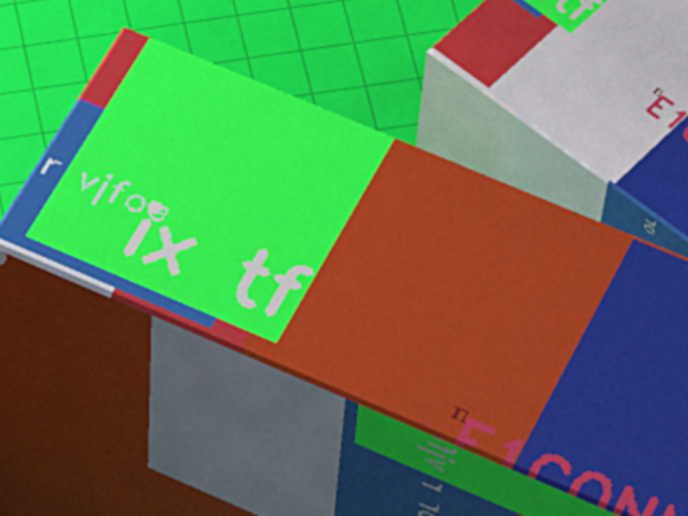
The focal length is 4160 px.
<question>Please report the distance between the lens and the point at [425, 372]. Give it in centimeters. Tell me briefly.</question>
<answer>It's about 73.8 centimetres away.</answer>
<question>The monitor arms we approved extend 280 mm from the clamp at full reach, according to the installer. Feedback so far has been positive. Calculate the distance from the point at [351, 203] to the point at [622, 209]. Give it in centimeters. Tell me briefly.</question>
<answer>Close to 30.2 centimetres.</answer>
